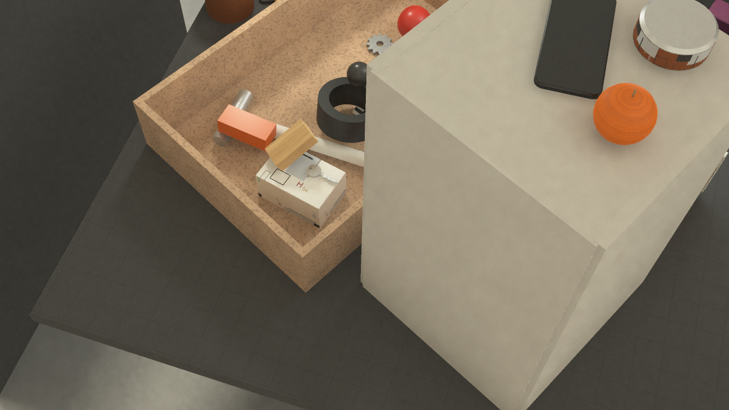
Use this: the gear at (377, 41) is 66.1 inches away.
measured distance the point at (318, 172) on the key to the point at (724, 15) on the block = 25.4 inches
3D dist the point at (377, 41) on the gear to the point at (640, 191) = 34.2 inches
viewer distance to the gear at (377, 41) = 66.1 inches
